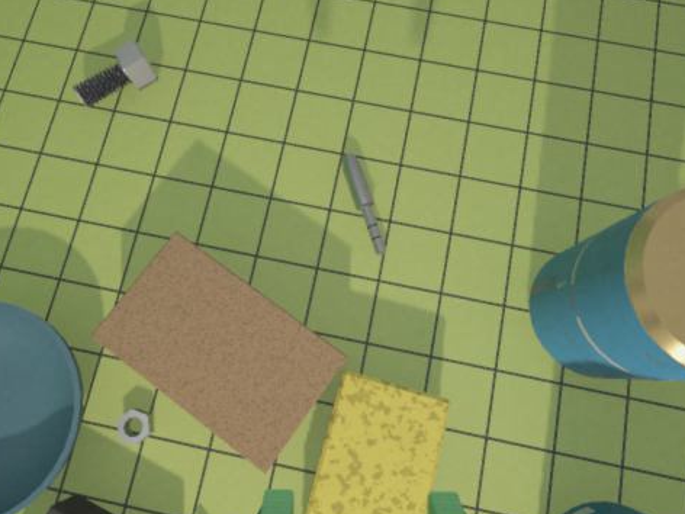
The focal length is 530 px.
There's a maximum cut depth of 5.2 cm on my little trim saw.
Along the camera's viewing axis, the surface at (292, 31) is 34 cm out.
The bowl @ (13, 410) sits 28 cm from the camera.
